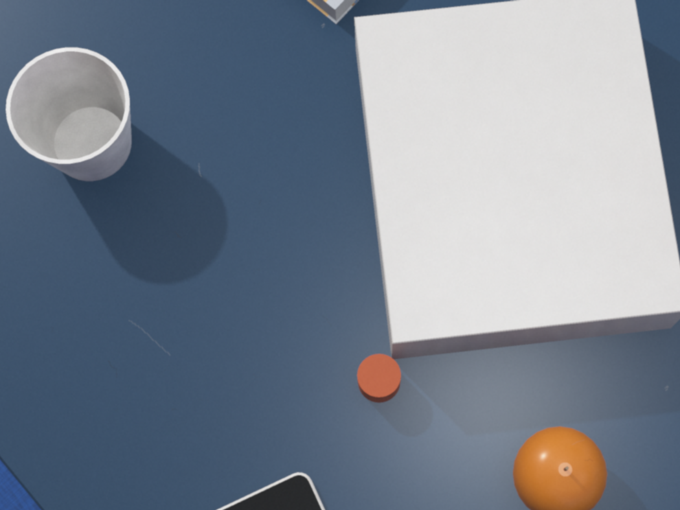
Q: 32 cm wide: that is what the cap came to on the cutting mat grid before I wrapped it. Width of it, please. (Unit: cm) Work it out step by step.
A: 32 cm can't be right, so I'll go by the picture.
Depth: about 102.8 cm
Edge pixels: (357, 378), (400, 378)
Size in pixels = 400 - 357 = 43 px
Focal length: about 1390 px
Physical size = depth * size in pixels / focal length = 102.8 * 43 / 1390 = 3.2 cm
